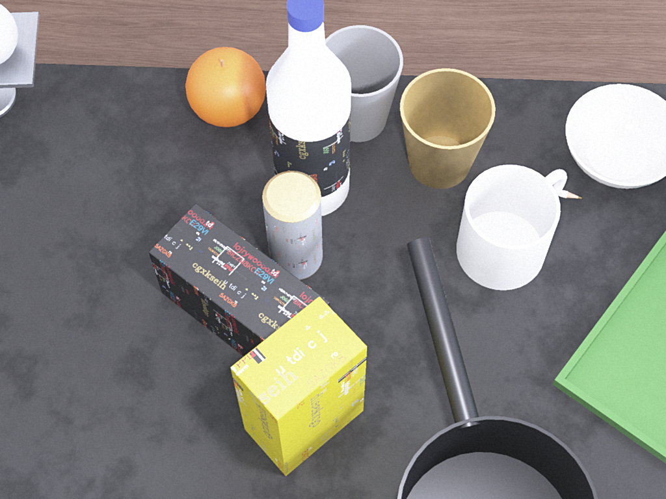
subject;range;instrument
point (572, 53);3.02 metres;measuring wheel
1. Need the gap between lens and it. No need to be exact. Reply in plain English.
Point (572, 53) has a depth from the camera of 3.02 metres.
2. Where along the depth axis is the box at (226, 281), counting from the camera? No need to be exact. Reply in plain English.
The depth at the box at (226, 281) is 1.42 metres.
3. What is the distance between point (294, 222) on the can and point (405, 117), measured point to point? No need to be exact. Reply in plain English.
The Euclidean distance from point (294, 222) on the can to point (405, 117) measures 0.24 metres.
